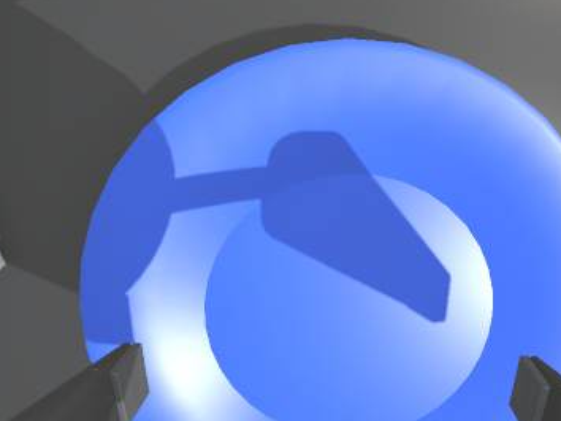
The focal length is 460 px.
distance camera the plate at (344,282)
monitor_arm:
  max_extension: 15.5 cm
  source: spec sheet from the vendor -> Roughly 13.8 cm
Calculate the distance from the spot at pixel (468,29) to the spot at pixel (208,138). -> Roughly 8.2 cm
